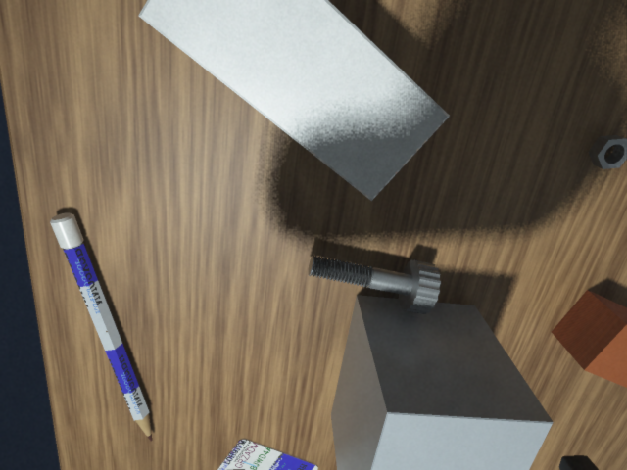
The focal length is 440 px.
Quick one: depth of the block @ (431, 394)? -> about 0.16 meters
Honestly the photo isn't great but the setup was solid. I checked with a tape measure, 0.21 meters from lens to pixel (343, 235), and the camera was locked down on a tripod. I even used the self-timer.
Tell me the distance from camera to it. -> 0.21 meters
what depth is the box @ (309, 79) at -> about 0.14 meters
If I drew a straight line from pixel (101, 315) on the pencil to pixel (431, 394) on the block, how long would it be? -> about 0.15 meters
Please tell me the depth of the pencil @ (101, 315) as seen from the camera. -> about 0.21 meters
